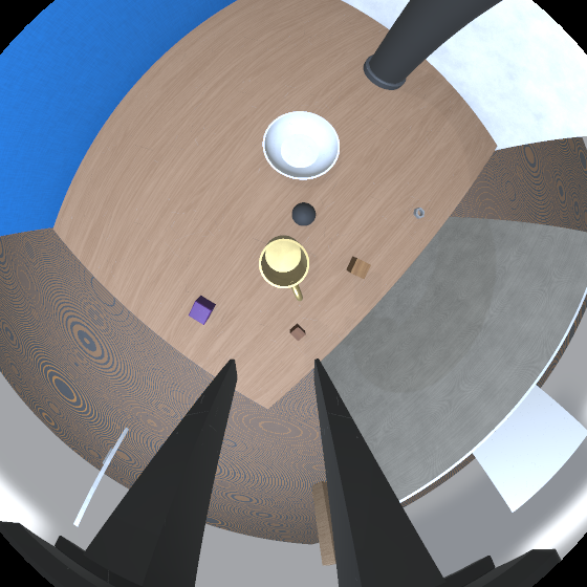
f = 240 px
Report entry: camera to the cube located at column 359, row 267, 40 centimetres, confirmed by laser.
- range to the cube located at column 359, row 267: 40 centimetres
